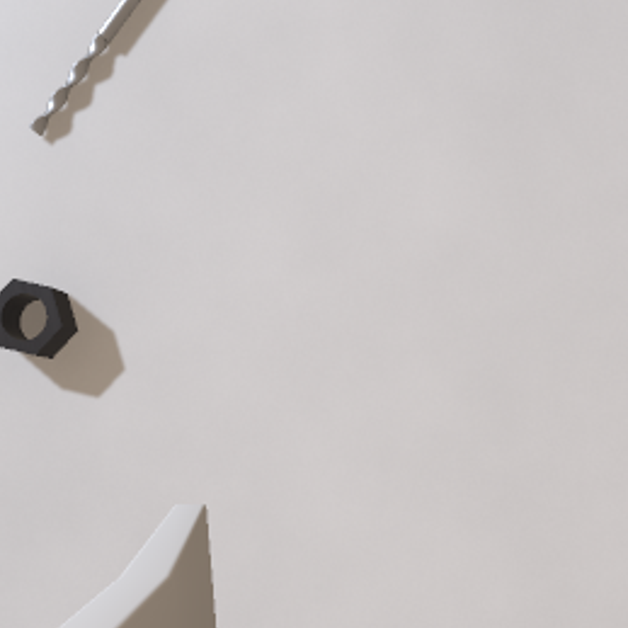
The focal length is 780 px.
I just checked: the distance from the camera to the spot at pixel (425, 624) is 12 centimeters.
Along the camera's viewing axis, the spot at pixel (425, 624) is 12 centimeters out.
